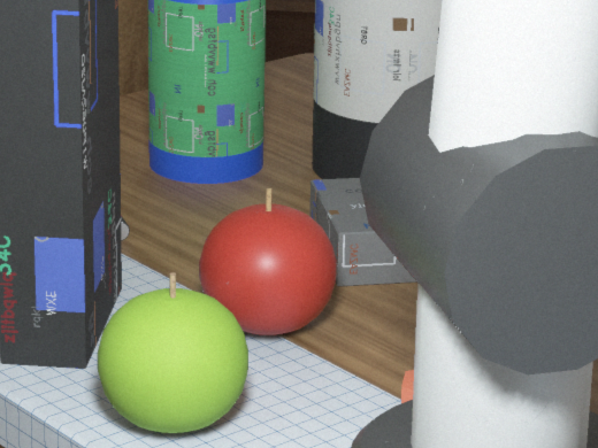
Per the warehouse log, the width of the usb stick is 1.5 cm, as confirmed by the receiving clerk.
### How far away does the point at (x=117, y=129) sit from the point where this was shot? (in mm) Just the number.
1033

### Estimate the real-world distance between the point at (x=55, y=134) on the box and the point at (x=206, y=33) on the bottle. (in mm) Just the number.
234

